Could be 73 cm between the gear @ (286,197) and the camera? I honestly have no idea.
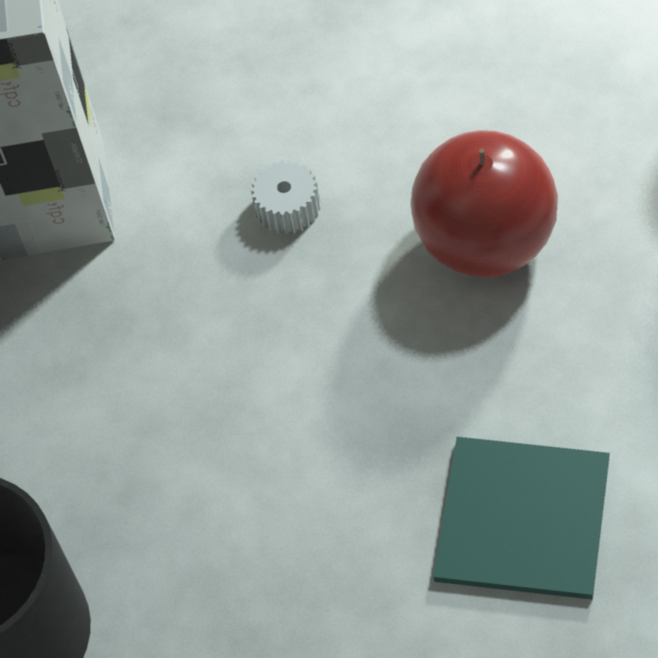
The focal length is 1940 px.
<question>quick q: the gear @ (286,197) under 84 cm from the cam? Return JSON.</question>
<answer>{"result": false}</answer>
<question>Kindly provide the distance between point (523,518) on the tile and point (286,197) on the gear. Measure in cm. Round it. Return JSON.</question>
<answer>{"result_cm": 22}</answer>
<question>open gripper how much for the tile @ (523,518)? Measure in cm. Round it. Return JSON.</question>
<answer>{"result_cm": 7}</answer>
